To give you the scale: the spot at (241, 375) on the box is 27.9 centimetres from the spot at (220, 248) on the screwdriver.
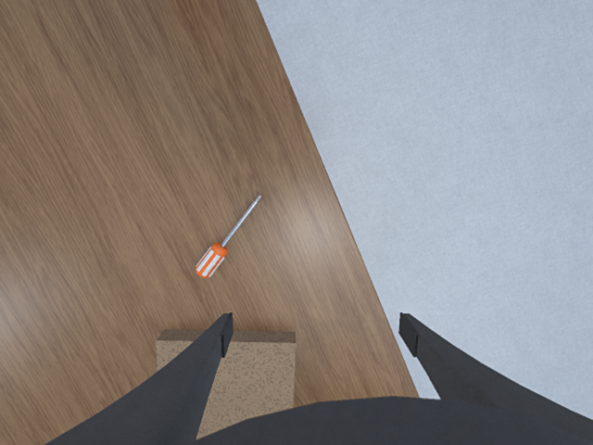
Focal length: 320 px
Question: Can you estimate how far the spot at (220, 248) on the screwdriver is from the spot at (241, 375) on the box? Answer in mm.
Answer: 279 mm.

